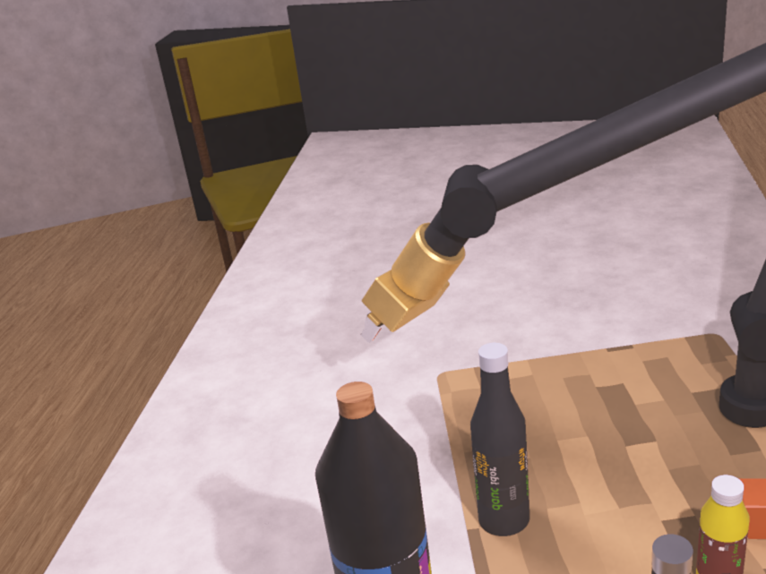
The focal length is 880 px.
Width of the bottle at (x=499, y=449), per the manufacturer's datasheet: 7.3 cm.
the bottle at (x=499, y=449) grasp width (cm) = 7.3
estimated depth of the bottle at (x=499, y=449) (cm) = 114.7
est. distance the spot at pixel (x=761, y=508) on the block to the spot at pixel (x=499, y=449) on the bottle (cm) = 35.7
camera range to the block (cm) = 116.5
